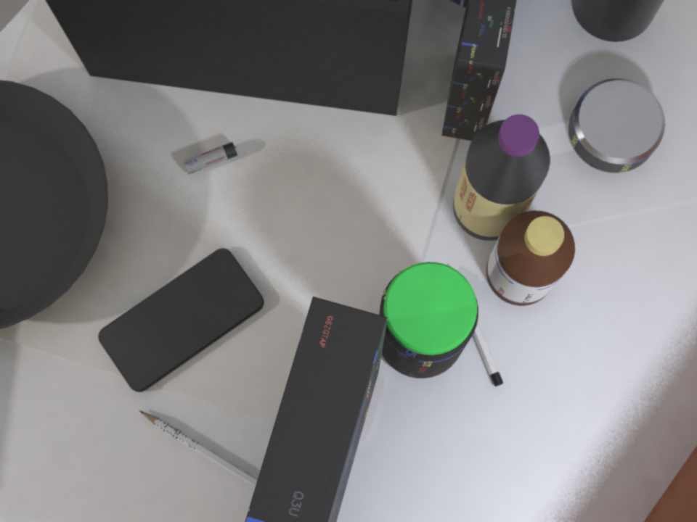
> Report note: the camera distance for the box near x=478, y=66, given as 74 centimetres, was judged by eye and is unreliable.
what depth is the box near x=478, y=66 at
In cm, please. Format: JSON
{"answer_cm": 88.2}
